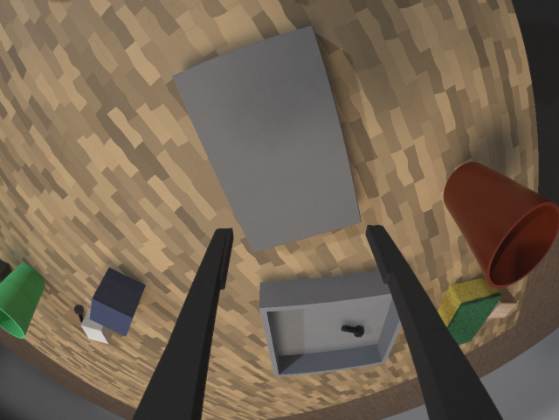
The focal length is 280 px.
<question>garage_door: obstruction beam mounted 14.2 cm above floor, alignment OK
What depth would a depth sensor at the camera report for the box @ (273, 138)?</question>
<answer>~17.7 cm</answer>
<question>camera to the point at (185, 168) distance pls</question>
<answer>~21 cm</answer>
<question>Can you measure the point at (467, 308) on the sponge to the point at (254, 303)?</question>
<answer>~25.5 cm</answer>
